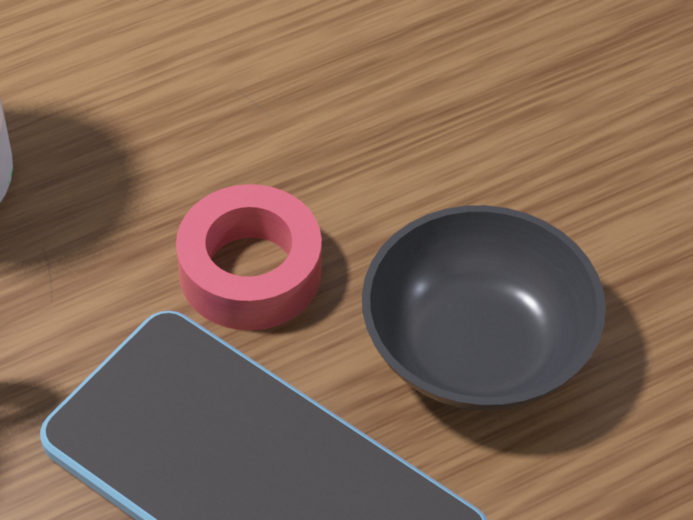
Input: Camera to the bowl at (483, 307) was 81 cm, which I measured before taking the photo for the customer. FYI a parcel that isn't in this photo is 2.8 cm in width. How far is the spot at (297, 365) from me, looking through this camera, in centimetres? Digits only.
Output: 79.8
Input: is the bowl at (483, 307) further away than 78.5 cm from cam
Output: yes
